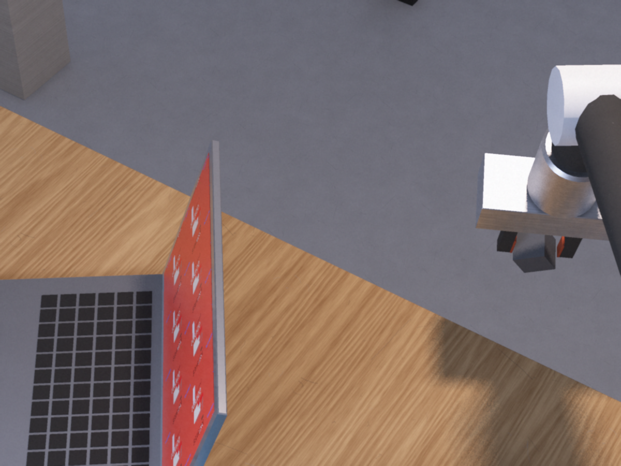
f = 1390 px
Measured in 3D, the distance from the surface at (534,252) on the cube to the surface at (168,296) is 0.36 meters.
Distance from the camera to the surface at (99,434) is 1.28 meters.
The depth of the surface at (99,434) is 1.28 meters.
